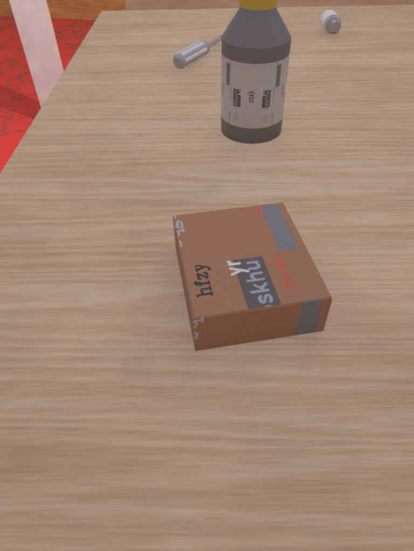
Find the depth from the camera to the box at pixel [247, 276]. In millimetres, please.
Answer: 235
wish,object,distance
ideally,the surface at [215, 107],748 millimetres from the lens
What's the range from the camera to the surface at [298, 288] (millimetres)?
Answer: 229
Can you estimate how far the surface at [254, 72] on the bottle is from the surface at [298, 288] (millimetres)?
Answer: 210
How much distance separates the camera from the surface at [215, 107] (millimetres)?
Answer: 450
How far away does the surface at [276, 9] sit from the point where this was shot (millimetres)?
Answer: 339
